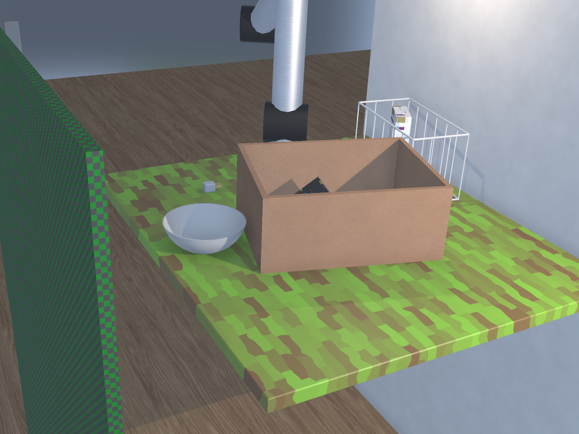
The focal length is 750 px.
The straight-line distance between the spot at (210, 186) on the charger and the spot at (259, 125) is 11 feet.
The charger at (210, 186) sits 6 feet from the camera.
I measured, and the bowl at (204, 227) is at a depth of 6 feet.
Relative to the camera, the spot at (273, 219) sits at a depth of 5 feet.
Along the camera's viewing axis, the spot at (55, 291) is 4 feet out.
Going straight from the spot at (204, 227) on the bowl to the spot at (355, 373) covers 2 feet.
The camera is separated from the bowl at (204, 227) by 6 feet.
